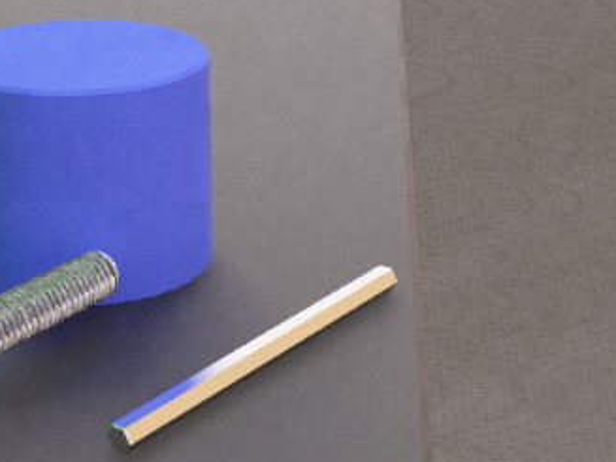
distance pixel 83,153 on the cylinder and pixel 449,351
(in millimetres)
1893 millimetres
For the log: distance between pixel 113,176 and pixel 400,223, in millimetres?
81 millimetres
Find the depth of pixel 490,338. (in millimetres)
2234 millimetres
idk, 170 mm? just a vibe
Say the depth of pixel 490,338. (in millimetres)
2234 millimetres
